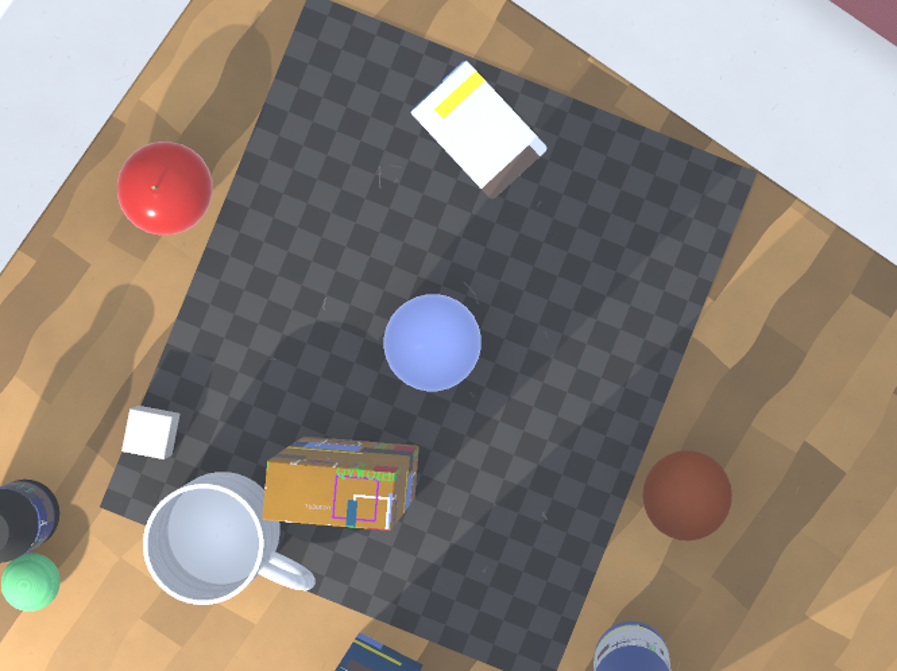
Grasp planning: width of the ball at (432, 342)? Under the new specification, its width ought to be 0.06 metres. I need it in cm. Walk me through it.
Distance from the camera ~ 163.5 cm
Endpoints: (385, 342), (480, 342)
Size in the image = 480 - 385 = 95 px
Focal length ~ 2410 px
Real size = distance from the camera * size in the image / focal length = 163.5 * 95 / 2410 = 6.4 cm
